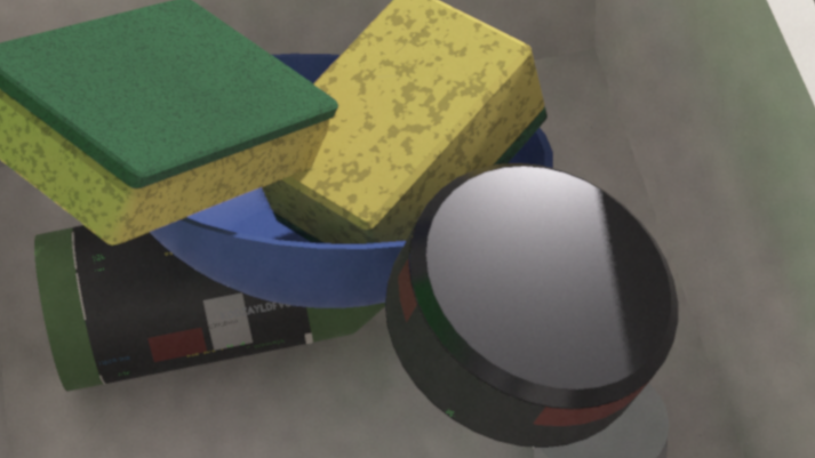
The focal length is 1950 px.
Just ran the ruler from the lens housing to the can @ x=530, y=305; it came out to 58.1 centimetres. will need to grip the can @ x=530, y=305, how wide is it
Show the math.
Depth = 58.1 cm, as given
Opposite edges: (408, 238), (654, 375)
Apparent size = sqrt((654 - 408)^2 + (375 - 238)^2) = 282 px
Real size = depth * apparent size / focal length = 58.1 * 282 / 1950 = 8.4 cm
